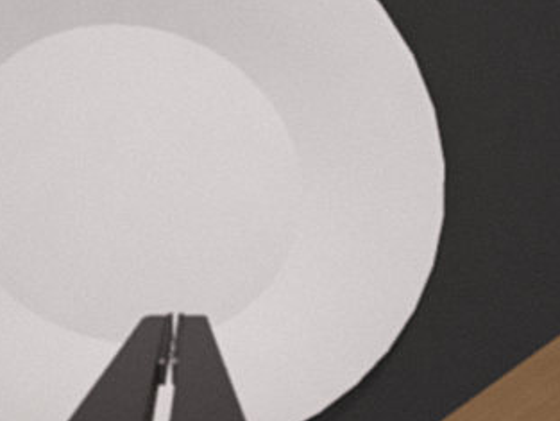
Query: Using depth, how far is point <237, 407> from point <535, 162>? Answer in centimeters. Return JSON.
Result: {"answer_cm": 20.8}
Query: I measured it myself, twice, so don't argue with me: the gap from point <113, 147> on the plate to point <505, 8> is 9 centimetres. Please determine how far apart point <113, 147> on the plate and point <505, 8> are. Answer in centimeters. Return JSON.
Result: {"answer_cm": 9}
